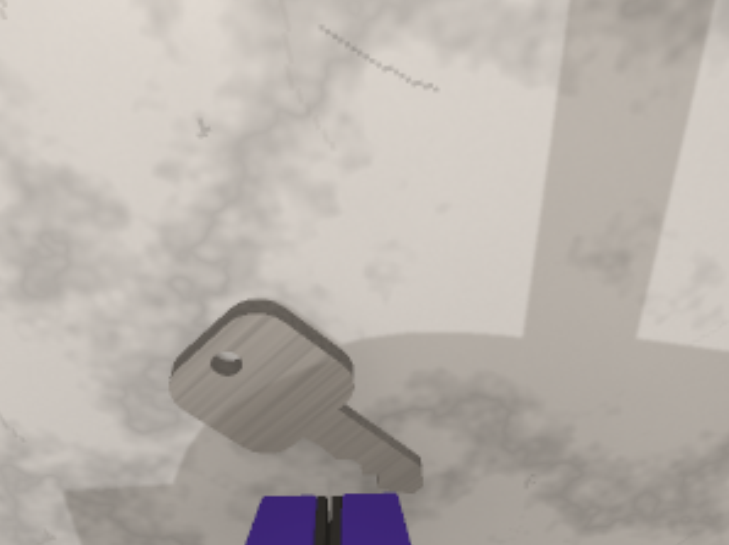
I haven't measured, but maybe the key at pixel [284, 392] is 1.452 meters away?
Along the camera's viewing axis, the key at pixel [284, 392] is 0.117 meters out.
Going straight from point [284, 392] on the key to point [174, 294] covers 0.019 meters.
